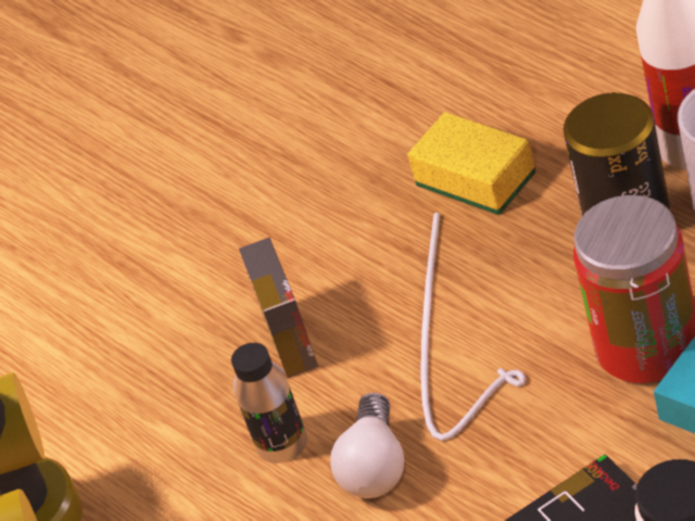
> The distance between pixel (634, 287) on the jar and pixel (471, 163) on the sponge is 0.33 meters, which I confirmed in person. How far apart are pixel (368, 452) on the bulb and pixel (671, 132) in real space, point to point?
roughly 0.47 meters
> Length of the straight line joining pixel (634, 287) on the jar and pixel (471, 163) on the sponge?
0.33 meters
